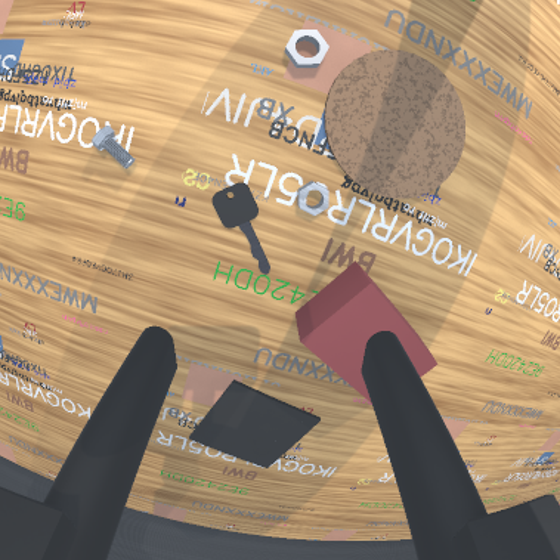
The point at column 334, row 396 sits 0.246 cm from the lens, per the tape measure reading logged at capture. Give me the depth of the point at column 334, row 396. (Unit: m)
About 0.246 m, going by the photo. Is 0.246 cm a typo?
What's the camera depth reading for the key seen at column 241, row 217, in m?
I'd estimate 0.185 m.
